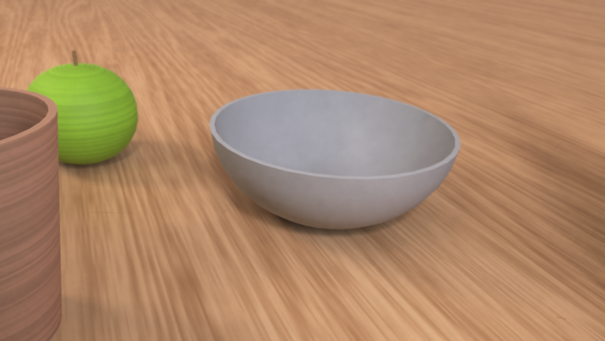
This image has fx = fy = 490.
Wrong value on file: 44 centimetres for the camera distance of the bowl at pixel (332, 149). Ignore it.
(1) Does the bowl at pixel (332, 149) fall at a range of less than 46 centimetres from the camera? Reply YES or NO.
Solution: YES
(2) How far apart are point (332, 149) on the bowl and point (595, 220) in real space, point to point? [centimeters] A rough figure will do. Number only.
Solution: 18
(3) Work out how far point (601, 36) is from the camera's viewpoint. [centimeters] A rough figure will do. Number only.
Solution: 109
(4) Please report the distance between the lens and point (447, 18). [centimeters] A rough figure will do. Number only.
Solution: 120
